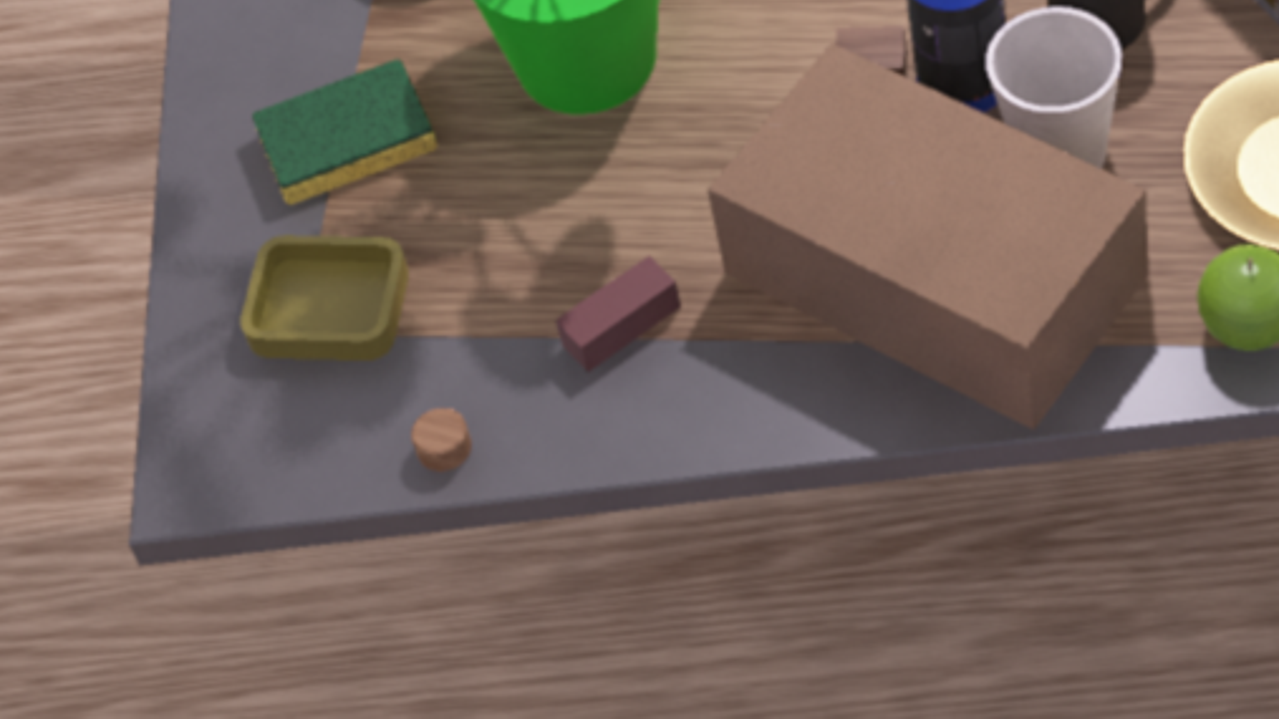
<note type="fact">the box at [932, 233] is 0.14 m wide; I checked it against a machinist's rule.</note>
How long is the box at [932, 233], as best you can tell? The span of the box at [932, 233] along its longest direction is 0.22 m.
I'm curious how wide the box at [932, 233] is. The box at [932, 233] has a width of 0.14 m.
